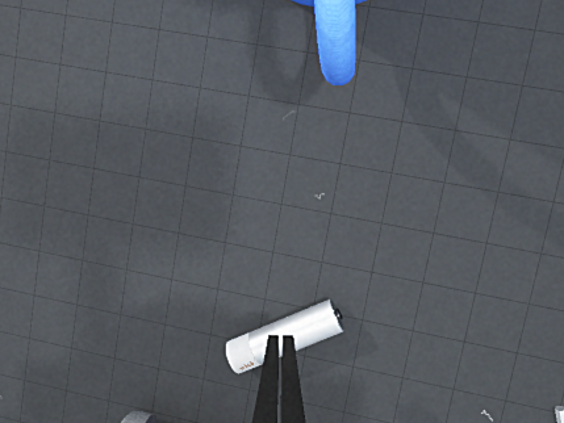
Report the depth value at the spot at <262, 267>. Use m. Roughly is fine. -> Its depth is about 0.22 m.
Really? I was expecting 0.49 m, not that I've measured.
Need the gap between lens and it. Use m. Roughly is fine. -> Around 0.22 m.
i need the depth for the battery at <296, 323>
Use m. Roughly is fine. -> Roughly 0.21 m.
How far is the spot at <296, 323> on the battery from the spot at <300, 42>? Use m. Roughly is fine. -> About 0.12 m, straight-line.
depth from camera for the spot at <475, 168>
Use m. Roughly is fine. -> Its depth is about 0.2 m.
